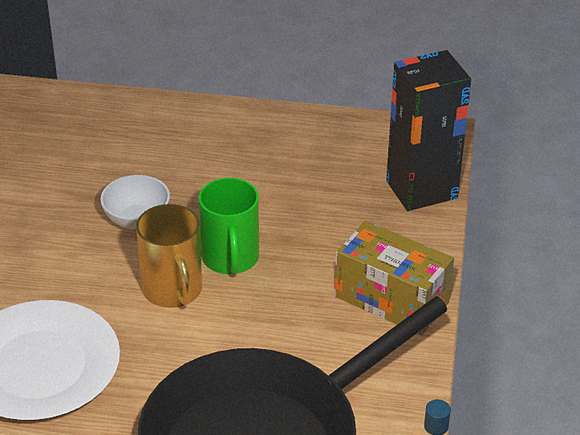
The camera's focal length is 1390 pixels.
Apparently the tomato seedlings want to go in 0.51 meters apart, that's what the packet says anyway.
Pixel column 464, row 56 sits 3.79 meters from the camera.
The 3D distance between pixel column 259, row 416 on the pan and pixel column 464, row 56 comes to 2.35 meters.
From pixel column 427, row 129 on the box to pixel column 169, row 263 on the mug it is 0.38 meters.
